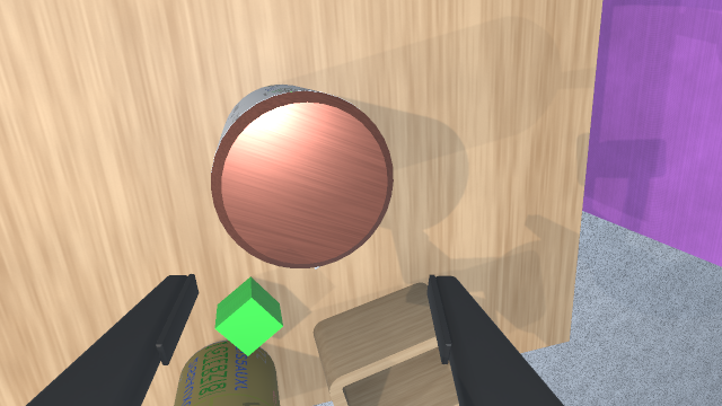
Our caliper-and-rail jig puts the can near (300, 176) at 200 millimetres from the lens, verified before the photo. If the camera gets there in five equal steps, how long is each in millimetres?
40 millimetres
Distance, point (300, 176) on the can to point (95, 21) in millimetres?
about 188 millimetres
